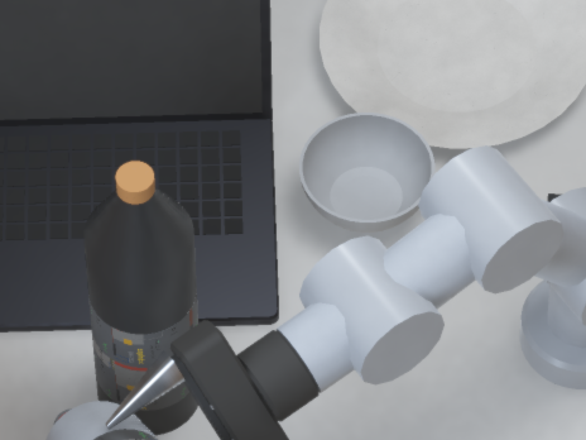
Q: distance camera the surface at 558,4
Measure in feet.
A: Approximately 10.9 ft.
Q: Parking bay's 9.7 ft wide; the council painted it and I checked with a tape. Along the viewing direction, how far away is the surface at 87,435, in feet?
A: Approximately 9.3 ft.
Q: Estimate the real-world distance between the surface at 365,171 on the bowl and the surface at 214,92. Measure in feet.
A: Approximately 0.5 ft.
